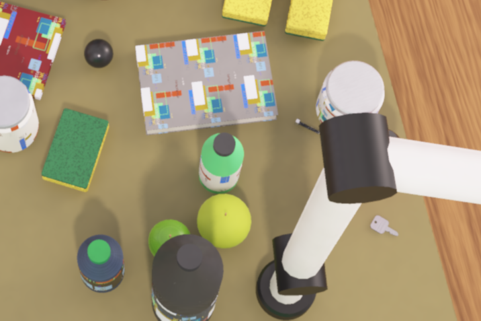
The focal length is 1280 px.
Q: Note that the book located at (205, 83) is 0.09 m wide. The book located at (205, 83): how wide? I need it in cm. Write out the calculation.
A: True size = 9.0 cm (your figure)
Answer: 9.0 cm
